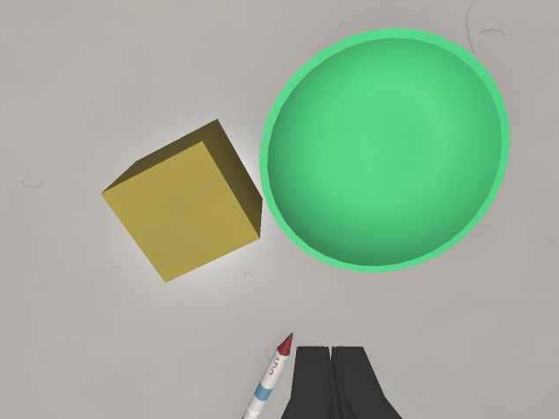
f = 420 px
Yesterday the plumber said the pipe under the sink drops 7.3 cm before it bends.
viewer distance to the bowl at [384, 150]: 17.1 cm
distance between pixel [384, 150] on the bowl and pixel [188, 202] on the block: 8.2 cm
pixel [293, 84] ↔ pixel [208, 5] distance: 4.5 cm
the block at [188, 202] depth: 14.1 cm
